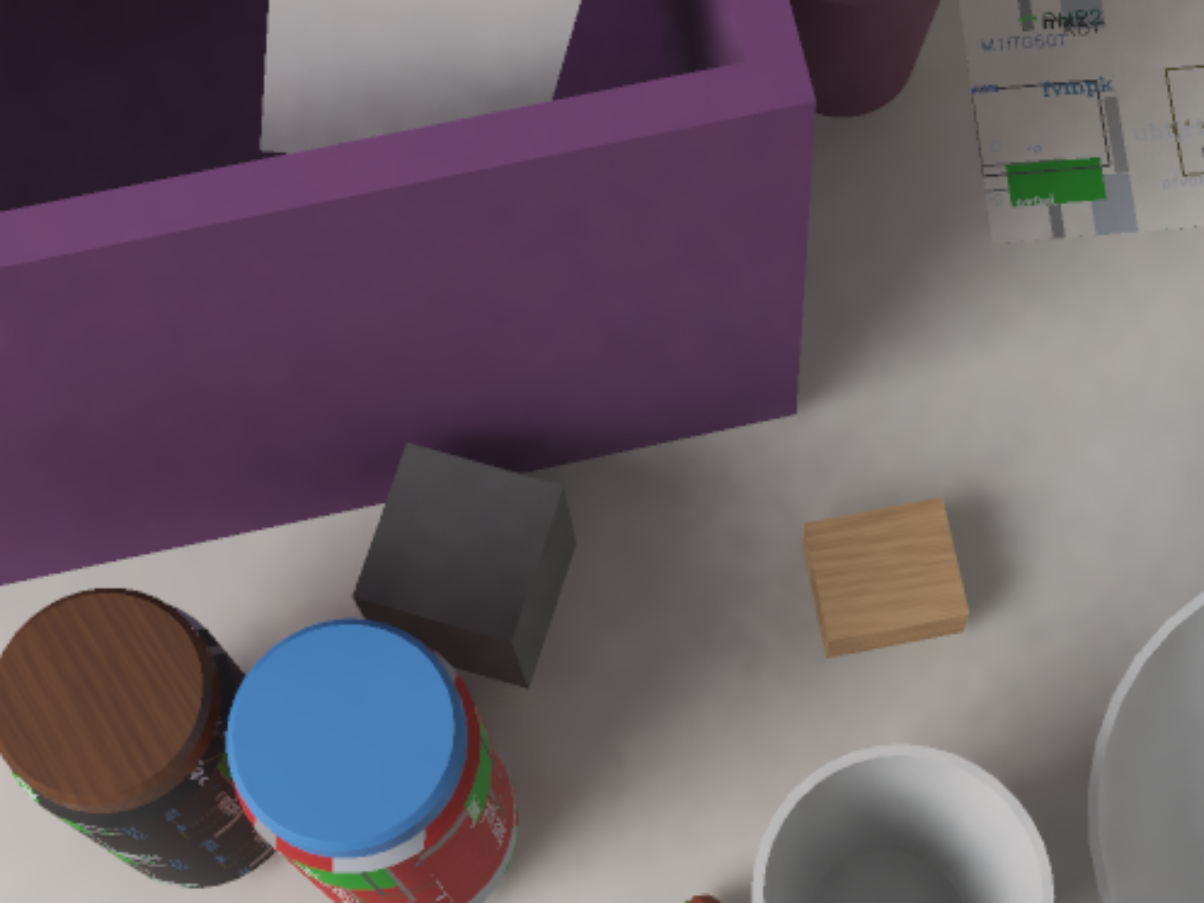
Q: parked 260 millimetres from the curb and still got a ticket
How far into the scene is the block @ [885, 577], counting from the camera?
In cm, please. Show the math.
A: Actual size ≈ 4.4 cm
Edge pixels: (813, 590), (956, 563)
Size in pixels = sqrt((956 - 813)^2 + (590 - 563)^2) = 146 px
Focal length ≈ 2420 px
Distance = focal length * actual size / size in pixels = 2420 * 4.4 / 146 = 72.9 cm
